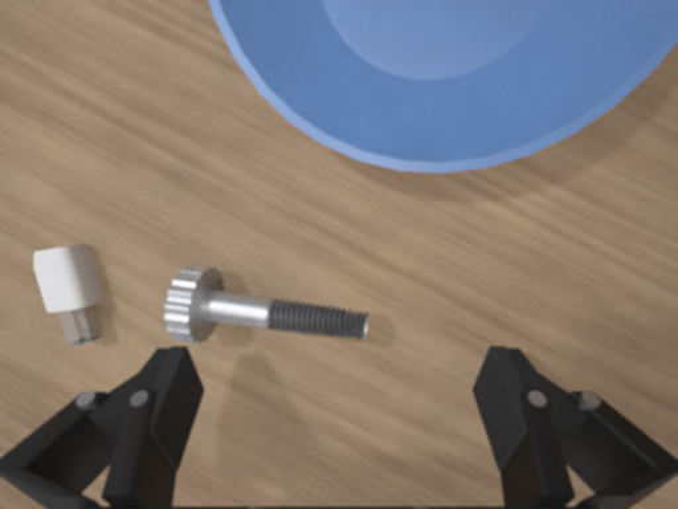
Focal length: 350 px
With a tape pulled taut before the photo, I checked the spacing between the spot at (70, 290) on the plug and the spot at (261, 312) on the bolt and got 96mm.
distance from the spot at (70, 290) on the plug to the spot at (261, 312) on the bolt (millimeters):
96
